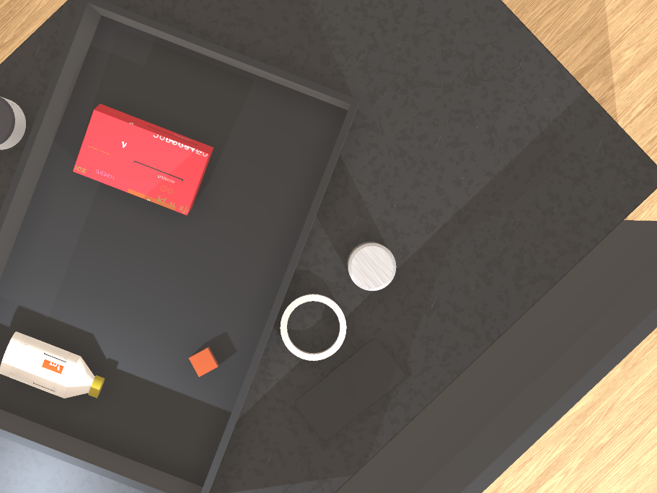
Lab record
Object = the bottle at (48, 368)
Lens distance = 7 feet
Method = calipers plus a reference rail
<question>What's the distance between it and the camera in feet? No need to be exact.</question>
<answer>Using the given value, 7 feet.</answer>
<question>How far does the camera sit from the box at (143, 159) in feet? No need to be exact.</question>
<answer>It's 7 feet away.</answer>
